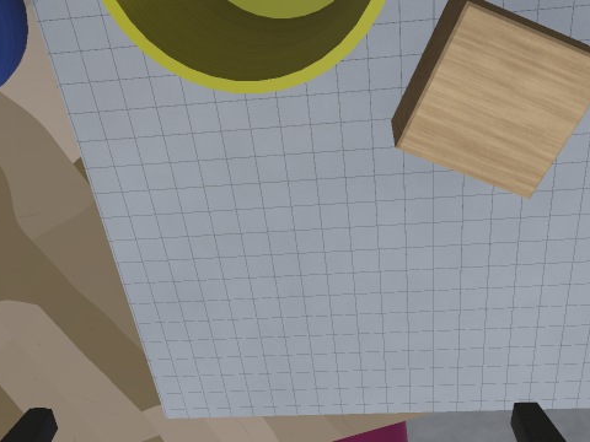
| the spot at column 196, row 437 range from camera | 322 millimeters |
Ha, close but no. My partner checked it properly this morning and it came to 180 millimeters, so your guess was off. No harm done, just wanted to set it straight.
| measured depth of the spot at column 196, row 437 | 180 millimeters |
